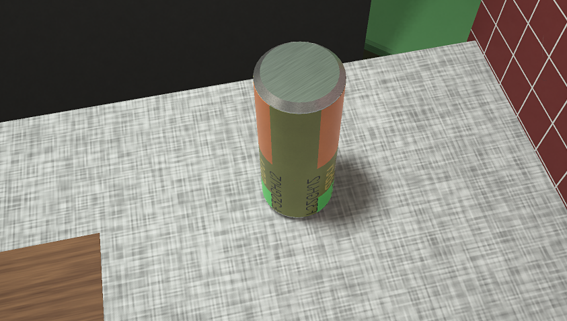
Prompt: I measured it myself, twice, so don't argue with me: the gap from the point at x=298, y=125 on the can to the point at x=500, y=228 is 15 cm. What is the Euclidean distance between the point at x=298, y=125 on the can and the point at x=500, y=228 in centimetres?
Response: 15 cm

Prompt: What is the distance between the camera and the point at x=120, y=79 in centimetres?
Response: 70.4 cm

